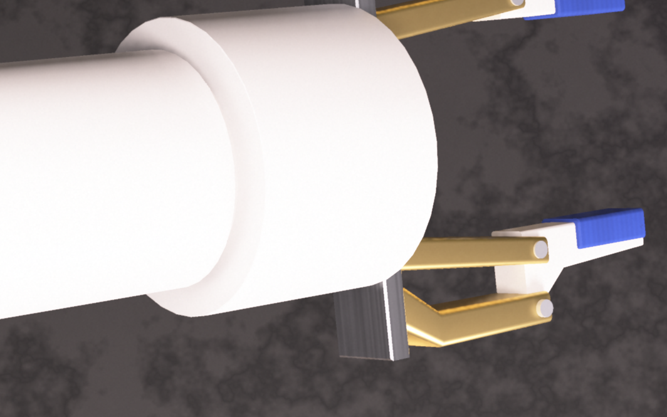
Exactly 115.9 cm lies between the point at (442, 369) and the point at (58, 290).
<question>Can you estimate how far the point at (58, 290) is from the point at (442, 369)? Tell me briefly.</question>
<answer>It comes to 115.9 cm.</answer>
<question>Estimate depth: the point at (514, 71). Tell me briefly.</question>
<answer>That's 166.6 cm.</answer>
